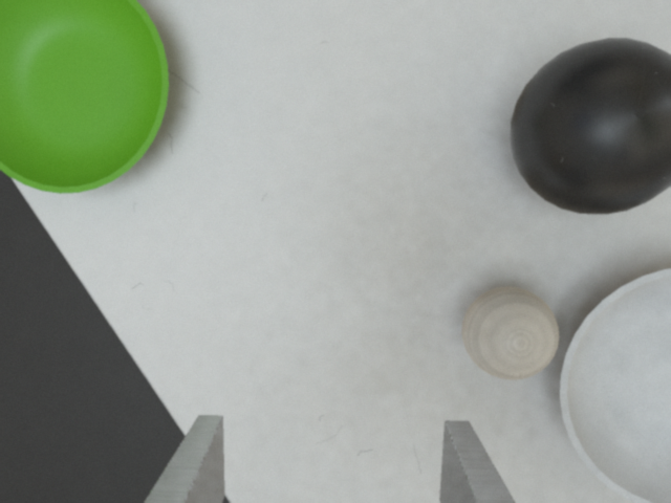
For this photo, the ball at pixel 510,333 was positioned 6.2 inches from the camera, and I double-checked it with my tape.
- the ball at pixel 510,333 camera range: 6.2 inches
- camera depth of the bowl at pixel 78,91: 7.6 inches
